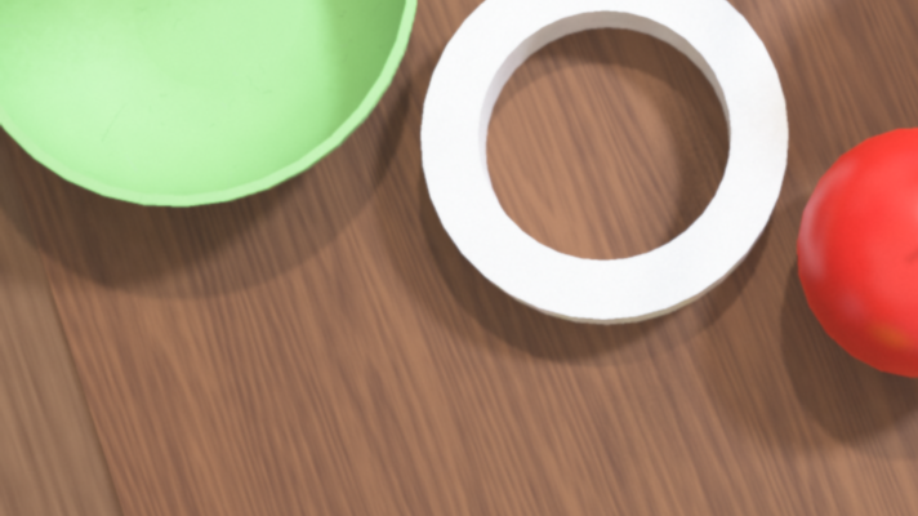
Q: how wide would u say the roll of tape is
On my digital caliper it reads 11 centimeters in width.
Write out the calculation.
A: Actual size ≈ 11.0 cm (given)
Answer: 11.0 cm
